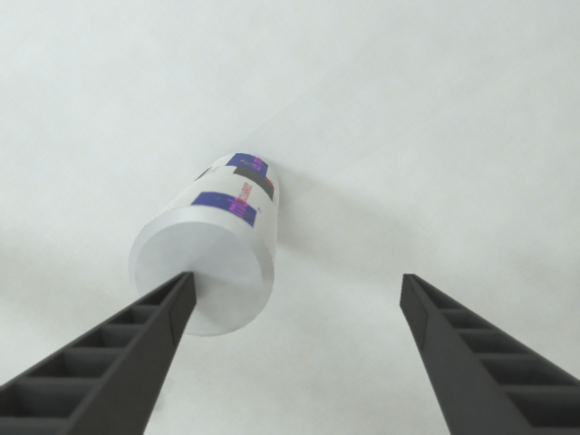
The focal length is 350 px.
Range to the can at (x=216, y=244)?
approx. 4.8 inches
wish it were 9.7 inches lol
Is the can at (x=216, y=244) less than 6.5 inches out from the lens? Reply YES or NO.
YES
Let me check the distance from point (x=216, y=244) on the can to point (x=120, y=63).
approx. 6.7 inches
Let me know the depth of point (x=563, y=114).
approx. 9.4 inches
